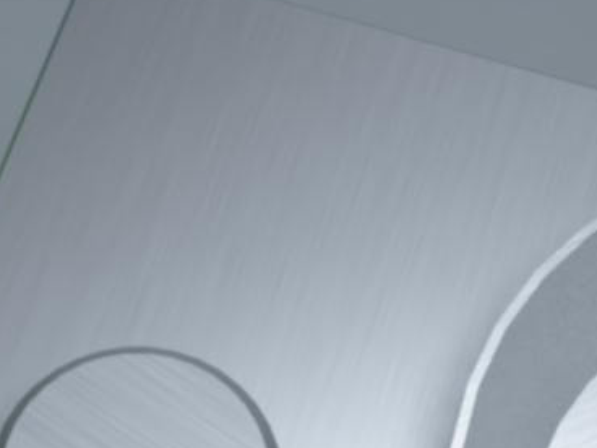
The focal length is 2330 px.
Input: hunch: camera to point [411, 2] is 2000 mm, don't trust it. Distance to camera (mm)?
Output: About 1516 mm
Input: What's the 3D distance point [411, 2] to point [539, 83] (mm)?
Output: About 753 mm
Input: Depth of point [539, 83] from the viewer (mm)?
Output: About 769 mm
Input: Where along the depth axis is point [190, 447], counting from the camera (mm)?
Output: About 668 mm
